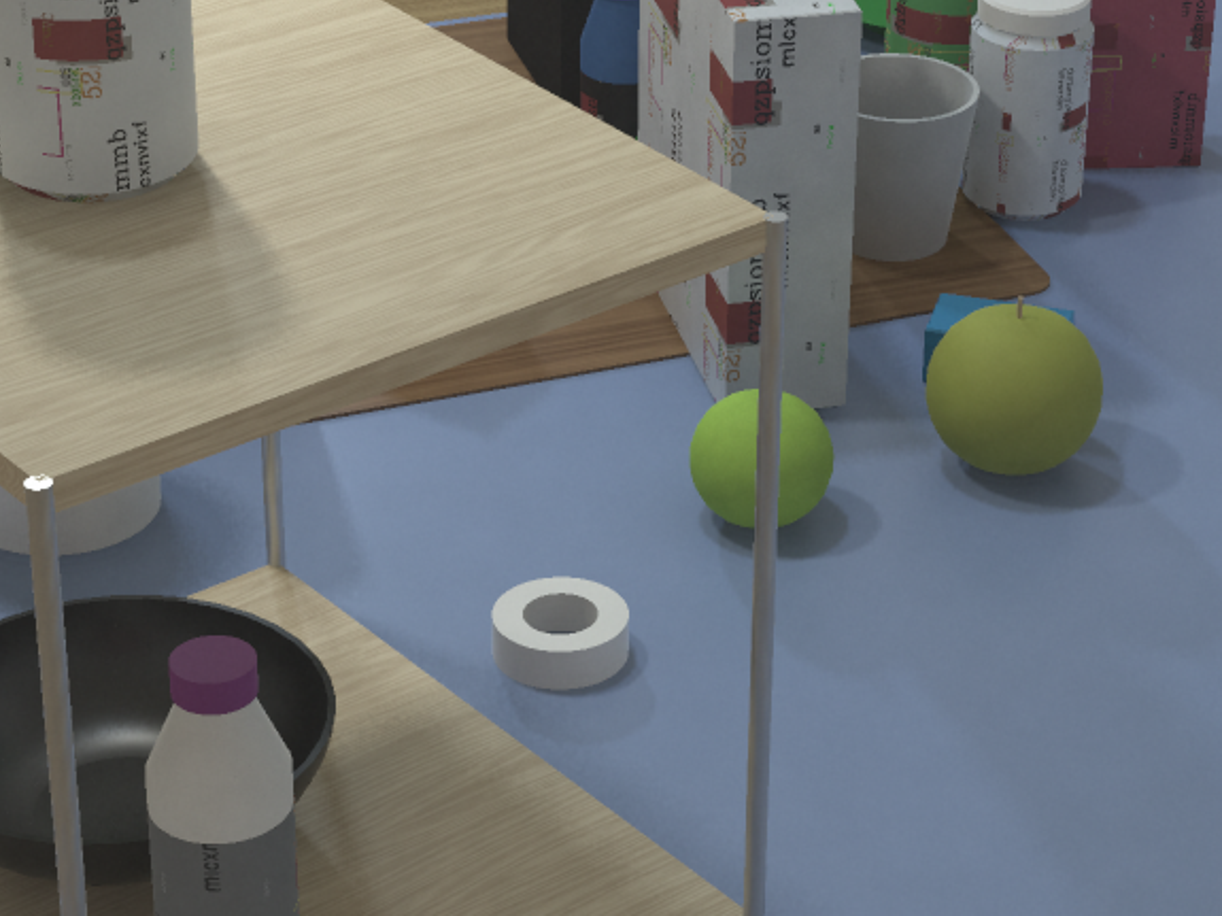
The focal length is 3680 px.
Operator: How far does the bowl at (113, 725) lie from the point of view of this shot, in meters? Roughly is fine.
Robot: 1.5
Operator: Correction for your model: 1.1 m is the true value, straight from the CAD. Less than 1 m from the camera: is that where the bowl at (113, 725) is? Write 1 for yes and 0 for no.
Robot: 0
